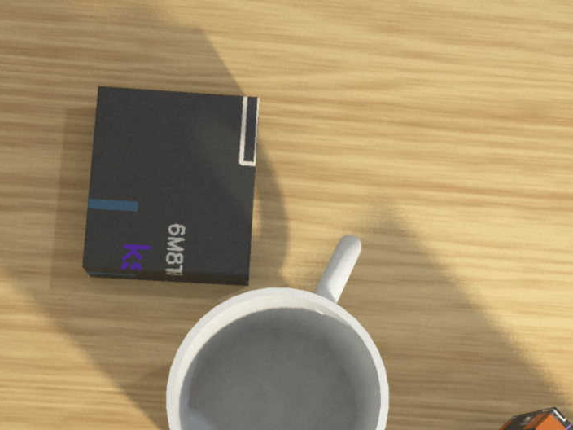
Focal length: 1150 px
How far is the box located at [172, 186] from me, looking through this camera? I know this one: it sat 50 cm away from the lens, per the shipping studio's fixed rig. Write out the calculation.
Depth ~ 50.0 cm, as given
There's nothing to calculate: the depth is 50.0 cm.
